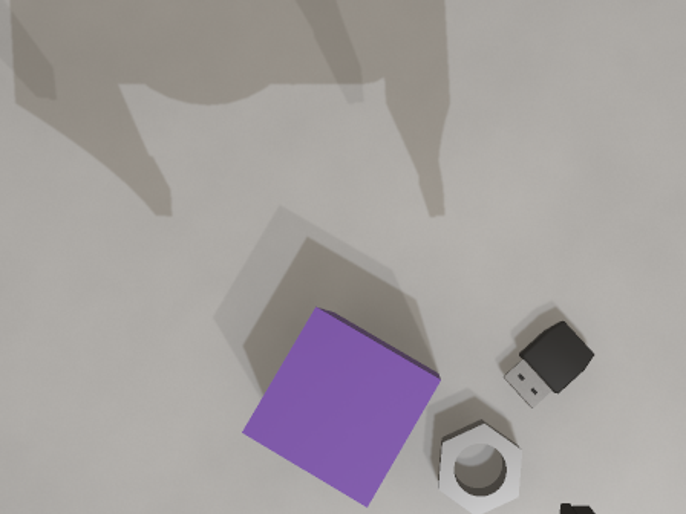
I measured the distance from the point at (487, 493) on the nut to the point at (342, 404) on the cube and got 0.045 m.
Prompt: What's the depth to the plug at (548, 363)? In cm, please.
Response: 17.2 cm

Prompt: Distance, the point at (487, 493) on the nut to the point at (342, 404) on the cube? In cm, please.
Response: 4.5 cm

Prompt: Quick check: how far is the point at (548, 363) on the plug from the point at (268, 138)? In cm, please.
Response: 8.9 cm

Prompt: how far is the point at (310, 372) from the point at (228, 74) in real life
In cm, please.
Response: 8.4 cm

